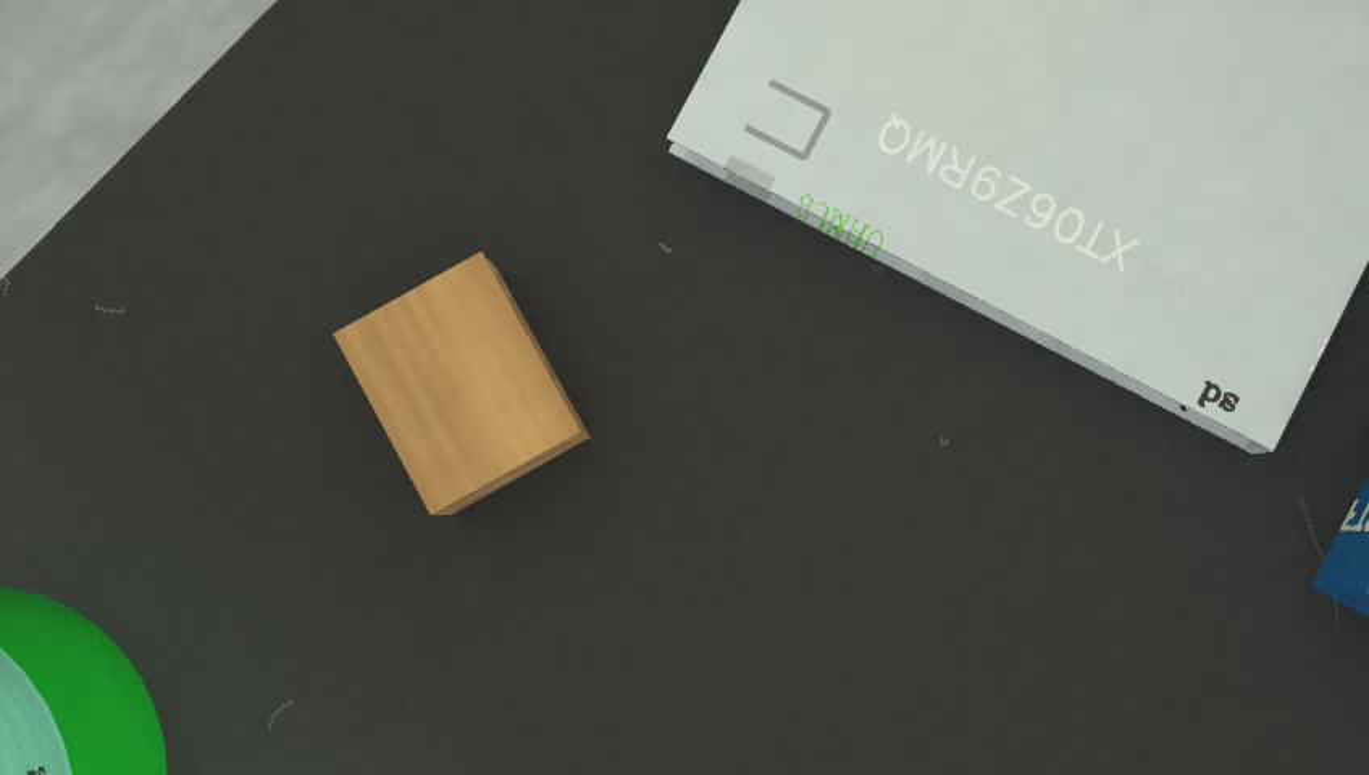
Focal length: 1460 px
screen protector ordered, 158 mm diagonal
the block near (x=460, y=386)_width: 32 mm
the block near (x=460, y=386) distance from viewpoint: 267 mm
